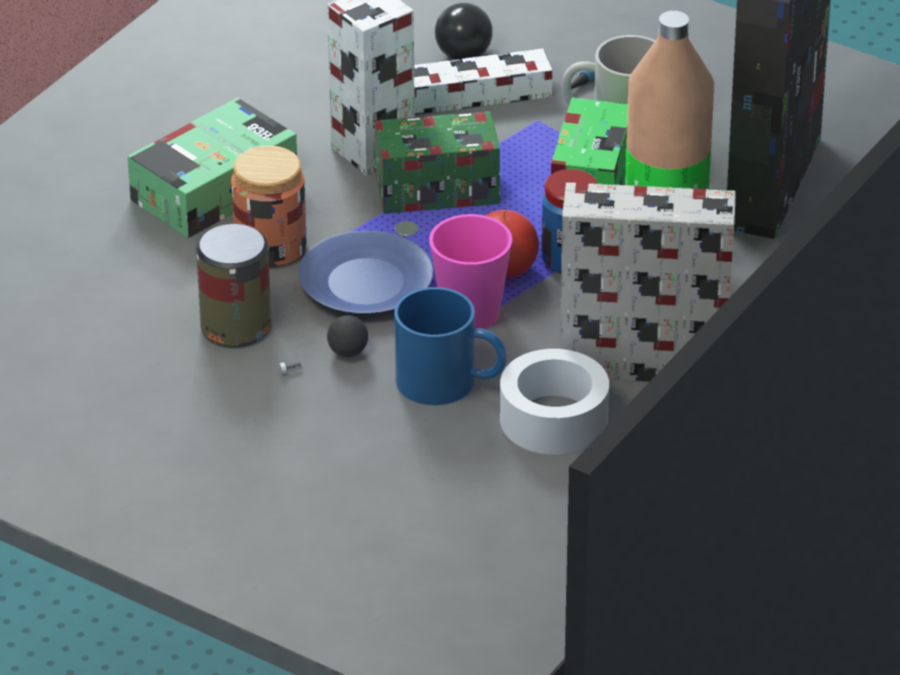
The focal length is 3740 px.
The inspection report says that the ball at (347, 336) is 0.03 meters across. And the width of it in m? 0.03 meters
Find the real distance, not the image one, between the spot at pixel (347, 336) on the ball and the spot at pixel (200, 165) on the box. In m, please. 0.22 meters
